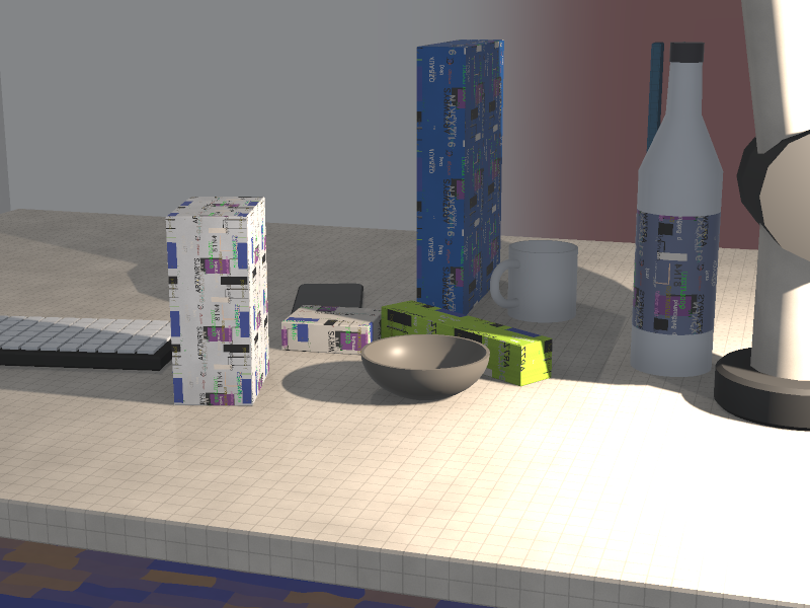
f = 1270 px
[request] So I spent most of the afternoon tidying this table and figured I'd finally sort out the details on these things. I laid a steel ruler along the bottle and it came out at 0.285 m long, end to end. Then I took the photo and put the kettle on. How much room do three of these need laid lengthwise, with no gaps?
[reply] 0.855 m
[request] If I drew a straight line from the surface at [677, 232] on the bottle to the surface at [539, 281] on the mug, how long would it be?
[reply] 0.225 m
